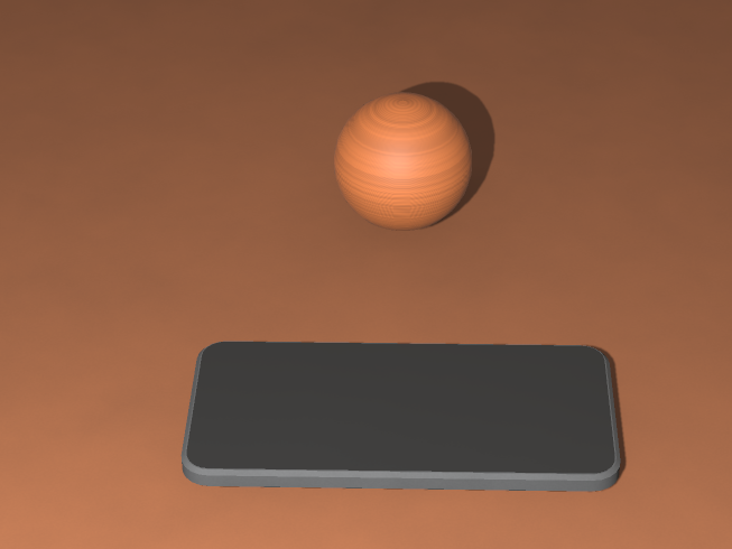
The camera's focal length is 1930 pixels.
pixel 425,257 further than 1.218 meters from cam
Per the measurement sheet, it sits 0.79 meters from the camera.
nope
